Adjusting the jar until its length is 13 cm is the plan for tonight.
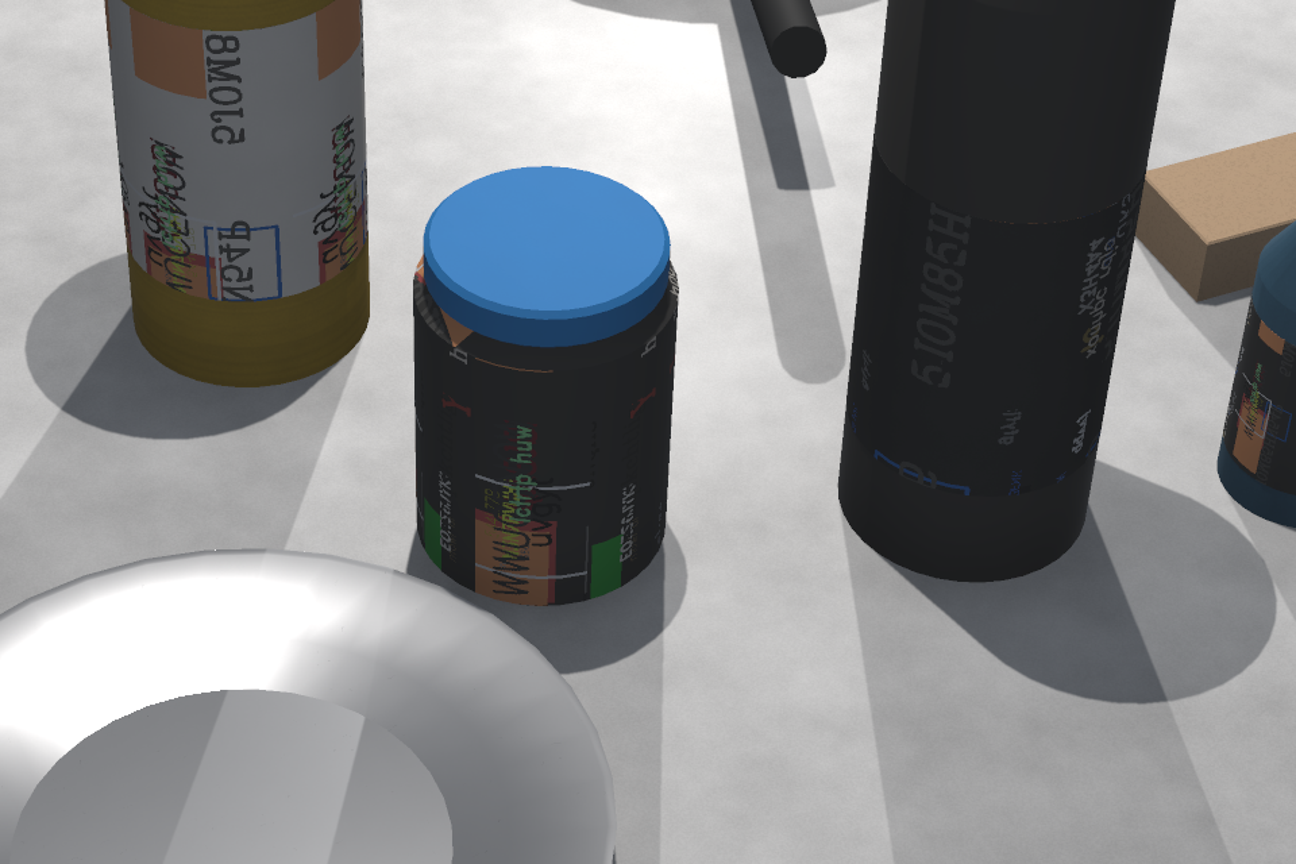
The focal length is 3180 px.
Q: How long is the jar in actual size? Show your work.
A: Depth ≈ 105.2 cm
Edges: (546, 166), (546, 605)
Size in pixels = 605 - 166 = 439 px
Physical size = depth * size in pixels / focal length = 105.2 * 439 / 3180 = 14.5 cm
